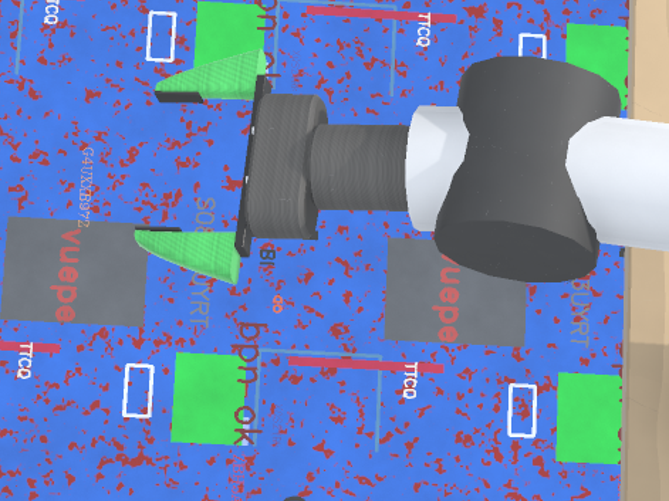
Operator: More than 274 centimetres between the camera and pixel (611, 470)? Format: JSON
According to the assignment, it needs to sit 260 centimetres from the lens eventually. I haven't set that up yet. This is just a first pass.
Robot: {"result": true}
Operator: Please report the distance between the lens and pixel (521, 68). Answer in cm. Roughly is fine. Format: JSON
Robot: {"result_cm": 239}
